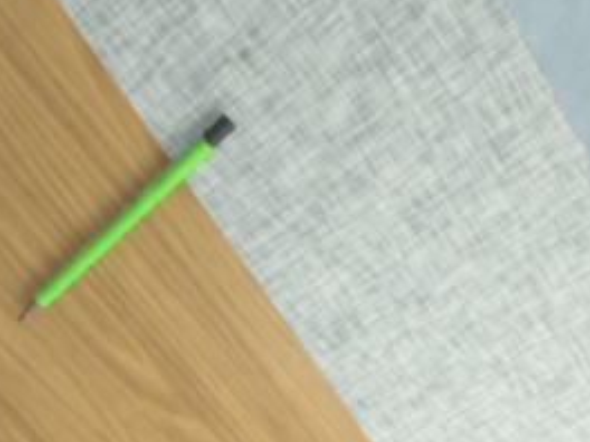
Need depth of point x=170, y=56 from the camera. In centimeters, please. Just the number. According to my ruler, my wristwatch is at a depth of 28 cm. 25
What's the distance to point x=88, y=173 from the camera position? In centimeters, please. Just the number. 25
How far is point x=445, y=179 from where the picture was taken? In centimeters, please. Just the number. 29
